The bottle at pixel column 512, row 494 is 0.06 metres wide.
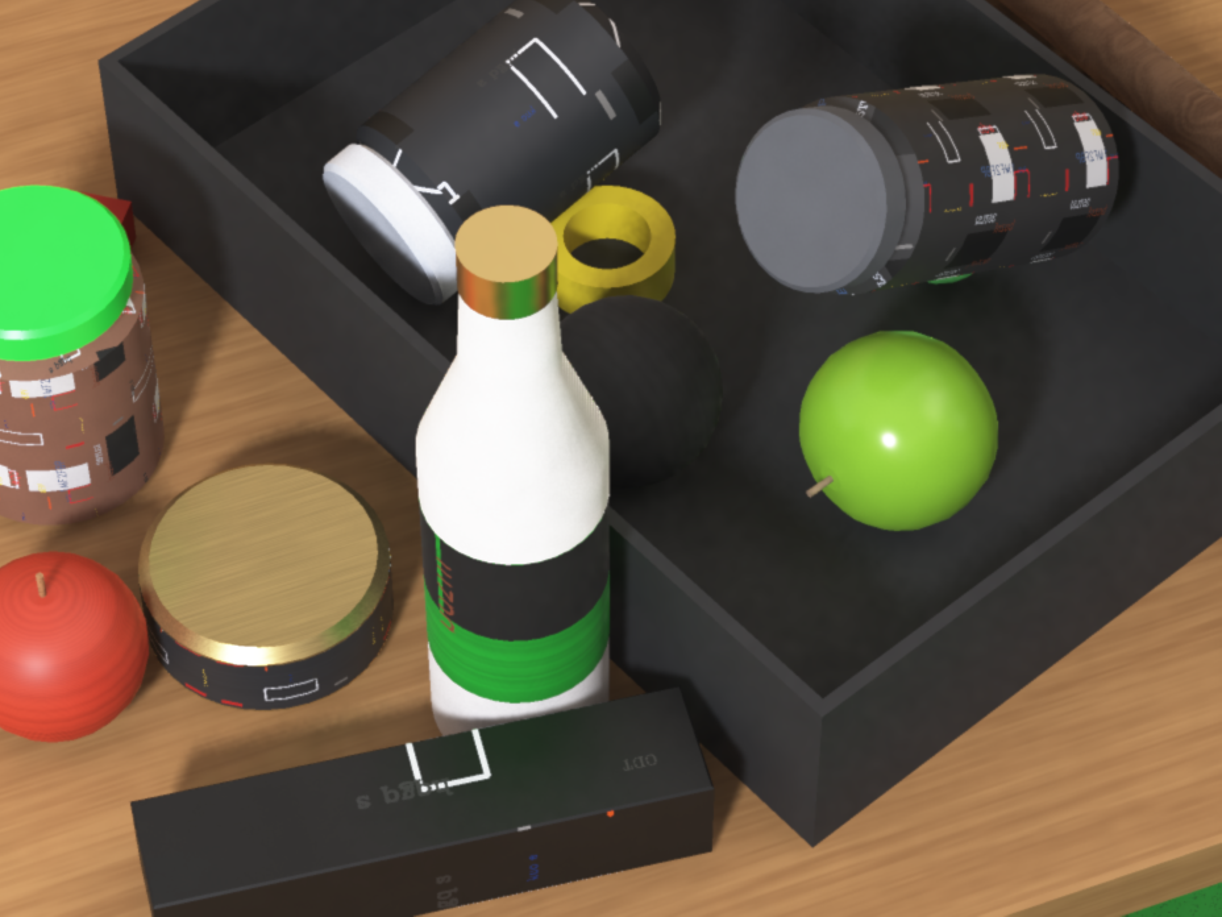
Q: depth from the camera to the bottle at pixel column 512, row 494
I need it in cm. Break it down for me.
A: Real size = 6.0 cm (from the question)
Edge pixels: (417, 473), (608, 463)
Apparent size = sqrt((608 - 417)**2 + (473 - 463)**2) = 191 px
Focal length ~ 3970 px
Distance = focal length * real size / apparent size = 3970 * 6.0 / 191 = 124.7 cm
